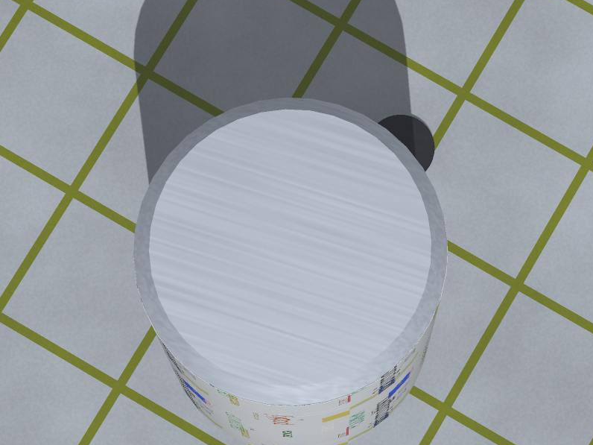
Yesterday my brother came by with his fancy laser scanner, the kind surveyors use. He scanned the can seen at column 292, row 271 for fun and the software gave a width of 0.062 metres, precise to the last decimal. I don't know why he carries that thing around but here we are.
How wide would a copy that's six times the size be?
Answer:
0.372 metres
